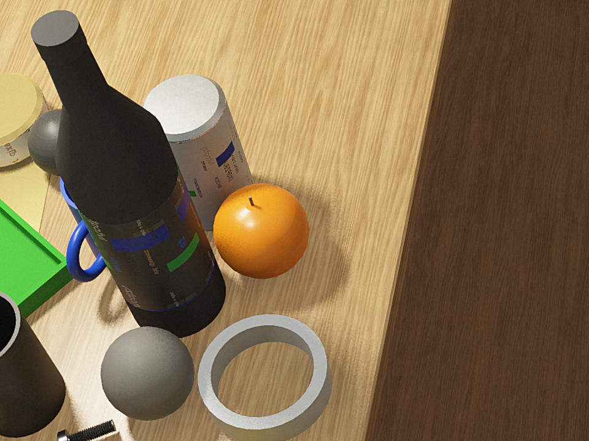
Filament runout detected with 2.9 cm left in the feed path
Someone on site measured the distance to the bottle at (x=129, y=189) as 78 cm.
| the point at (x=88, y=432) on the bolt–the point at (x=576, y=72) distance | 119 cm |
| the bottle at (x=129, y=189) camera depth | 78 cm |
